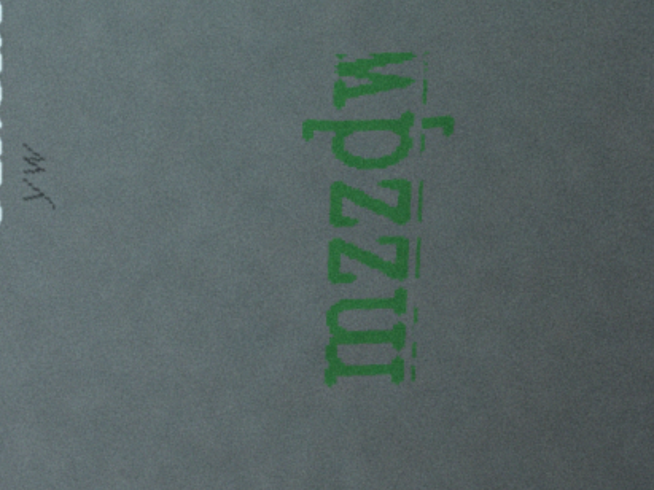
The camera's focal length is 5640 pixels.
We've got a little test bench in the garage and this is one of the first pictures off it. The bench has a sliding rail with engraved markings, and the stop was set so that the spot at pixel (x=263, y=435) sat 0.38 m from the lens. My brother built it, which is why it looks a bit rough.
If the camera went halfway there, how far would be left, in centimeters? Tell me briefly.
Going by the figure you gave, it's 19 cm.
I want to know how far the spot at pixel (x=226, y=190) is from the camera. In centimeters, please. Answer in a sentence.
Seen from the camera, the spot at pixel (x=226, y=190) lies at a depth of 37.2 cm.
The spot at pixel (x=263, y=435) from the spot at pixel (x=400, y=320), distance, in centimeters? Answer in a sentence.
A straight line from the spot at pixel (x=263, y=435) to the spot at pixel (x=400, y=320) would be 1.3 cm long.
